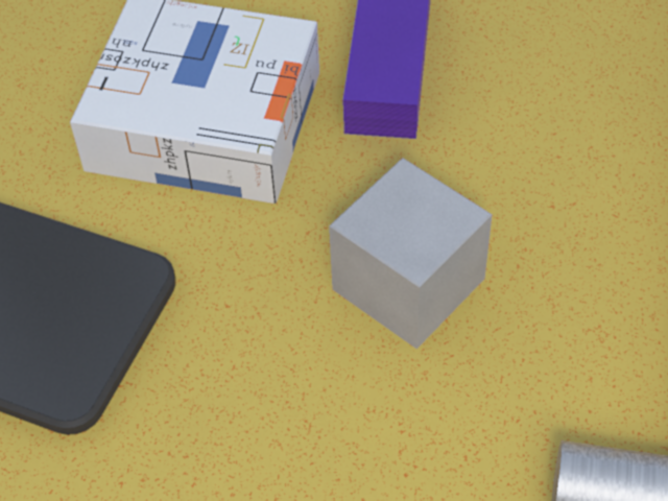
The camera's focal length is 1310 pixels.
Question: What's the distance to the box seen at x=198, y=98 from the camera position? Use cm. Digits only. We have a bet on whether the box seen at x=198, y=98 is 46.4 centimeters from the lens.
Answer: 49.8

